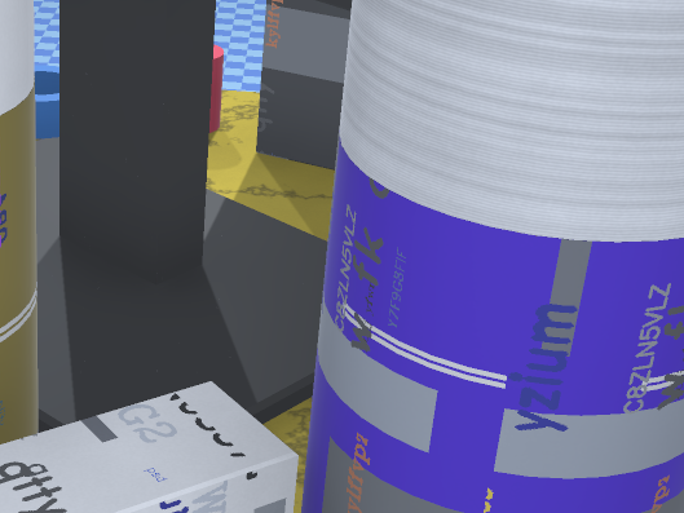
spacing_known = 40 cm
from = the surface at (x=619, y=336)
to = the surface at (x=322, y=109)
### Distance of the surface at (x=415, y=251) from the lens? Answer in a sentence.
Relative to the camera, the surface at (x=415, y=251) sits at a depth of 29.1 cm.

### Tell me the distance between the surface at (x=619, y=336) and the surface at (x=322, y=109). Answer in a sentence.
Taking depth into account, the surface at (x=619, y=336) and the surface at (x=322, y=109) are 40 cm apart.

